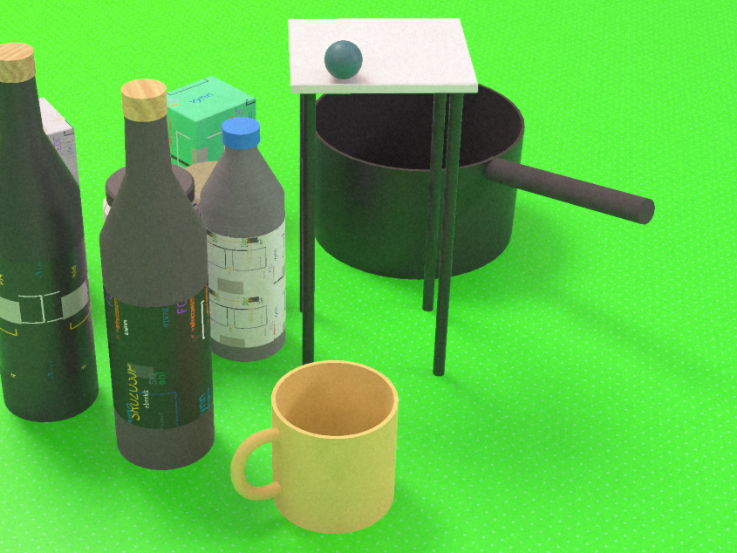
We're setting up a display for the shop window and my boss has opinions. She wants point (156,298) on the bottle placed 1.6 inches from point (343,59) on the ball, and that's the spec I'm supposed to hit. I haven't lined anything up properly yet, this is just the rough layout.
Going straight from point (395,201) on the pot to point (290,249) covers 5.3 inches.
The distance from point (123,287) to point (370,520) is 9.6 inches.
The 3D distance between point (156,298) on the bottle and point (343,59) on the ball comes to 8.5 inches.
